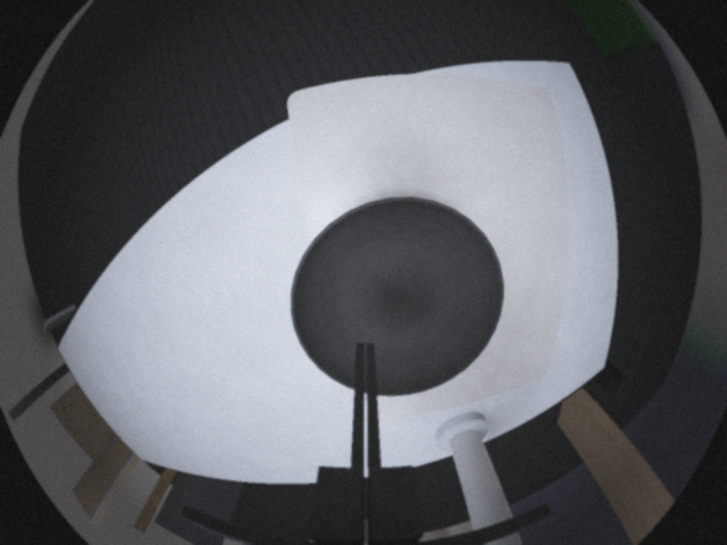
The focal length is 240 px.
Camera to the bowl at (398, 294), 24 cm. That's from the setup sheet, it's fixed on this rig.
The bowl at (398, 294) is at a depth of 24 cm.
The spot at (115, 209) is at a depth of 78.5 cm.
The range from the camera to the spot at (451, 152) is 20.4 cm.
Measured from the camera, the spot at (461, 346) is 22.7 cm away.
